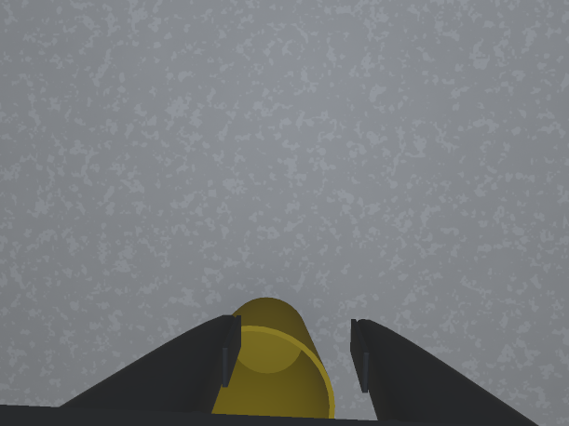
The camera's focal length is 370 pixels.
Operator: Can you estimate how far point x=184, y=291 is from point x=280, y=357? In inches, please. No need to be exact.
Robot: 4
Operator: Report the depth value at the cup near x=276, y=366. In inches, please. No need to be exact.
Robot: 12
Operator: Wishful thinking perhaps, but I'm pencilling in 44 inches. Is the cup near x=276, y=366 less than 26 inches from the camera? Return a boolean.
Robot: true
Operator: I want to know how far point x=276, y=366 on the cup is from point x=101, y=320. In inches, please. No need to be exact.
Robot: 6
